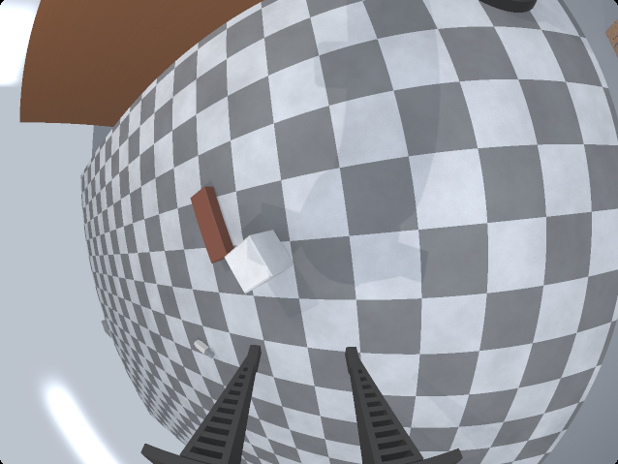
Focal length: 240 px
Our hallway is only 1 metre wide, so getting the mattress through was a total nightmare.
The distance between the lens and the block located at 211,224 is 0.23 metres.
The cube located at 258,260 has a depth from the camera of 0.18 metres.
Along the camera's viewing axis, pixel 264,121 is 0.21 metres out.
